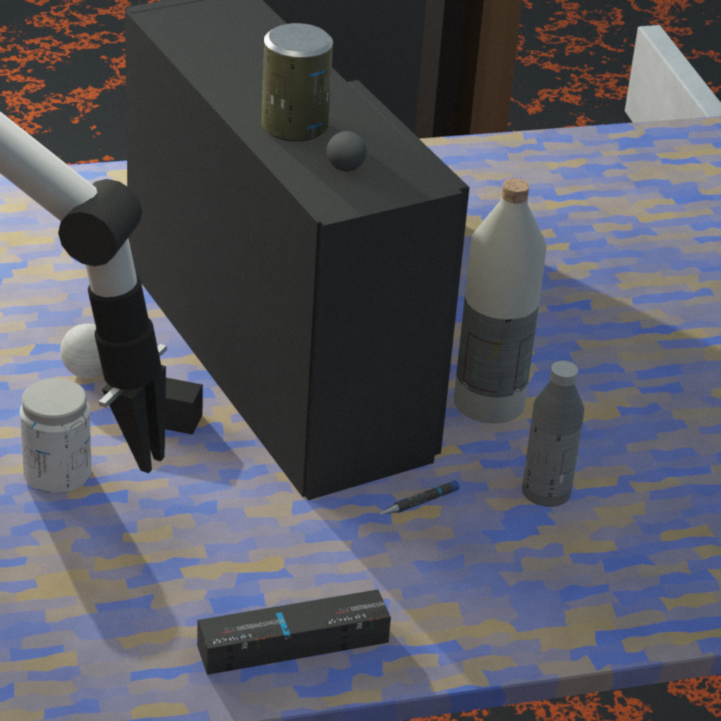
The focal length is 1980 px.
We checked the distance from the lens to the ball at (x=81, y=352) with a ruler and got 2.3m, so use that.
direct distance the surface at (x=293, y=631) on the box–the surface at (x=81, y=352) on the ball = 0.5m.
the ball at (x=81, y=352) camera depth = 2.3m.
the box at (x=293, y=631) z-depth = 1.97m.
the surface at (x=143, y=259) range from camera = 2.48m.
